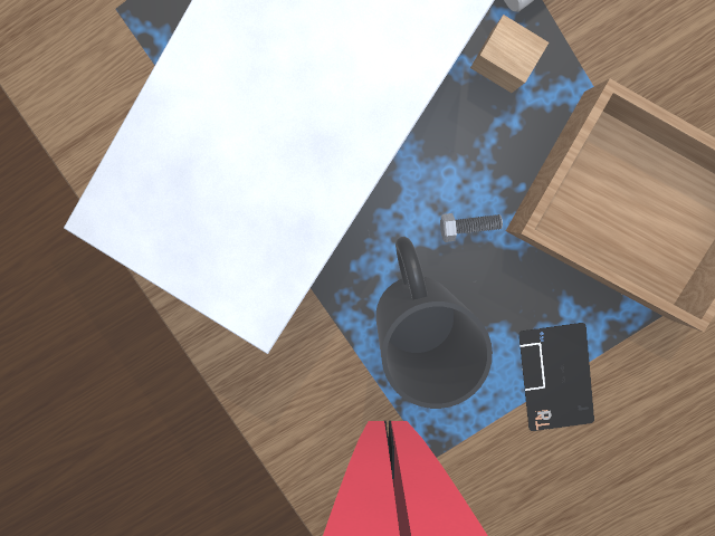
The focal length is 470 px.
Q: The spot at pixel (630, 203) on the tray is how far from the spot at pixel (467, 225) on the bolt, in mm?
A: 130
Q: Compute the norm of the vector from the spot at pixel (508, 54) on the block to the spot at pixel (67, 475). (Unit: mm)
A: 1622
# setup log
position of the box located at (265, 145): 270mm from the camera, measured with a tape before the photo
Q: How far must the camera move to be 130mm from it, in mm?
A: 140
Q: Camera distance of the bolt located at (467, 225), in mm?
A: 357
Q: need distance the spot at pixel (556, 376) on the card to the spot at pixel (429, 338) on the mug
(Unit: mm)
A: 110
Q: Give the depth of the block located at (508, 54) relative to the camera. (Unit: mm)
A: 326
